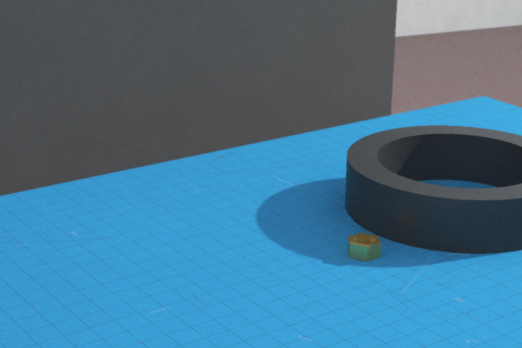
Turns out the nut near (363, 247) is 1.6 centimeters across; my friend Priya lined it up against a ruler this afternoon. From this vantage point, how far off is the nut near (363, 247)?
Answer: The camera is 50.8 centimeters from the nut near (363, 247).
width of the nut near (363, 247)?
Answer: 1.6 centimeters wide.
